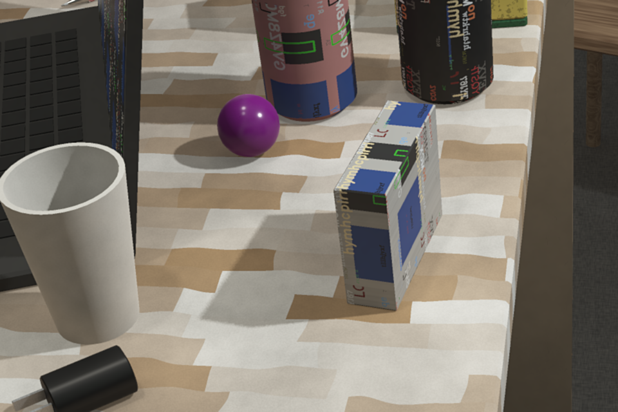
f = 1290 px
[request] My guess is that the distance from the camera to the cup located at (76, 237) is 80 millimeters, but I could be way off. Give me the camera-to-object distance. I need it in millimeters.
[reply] about 643 millimeters
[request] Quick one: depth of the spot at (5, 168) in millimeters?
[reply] about 825 millimeters
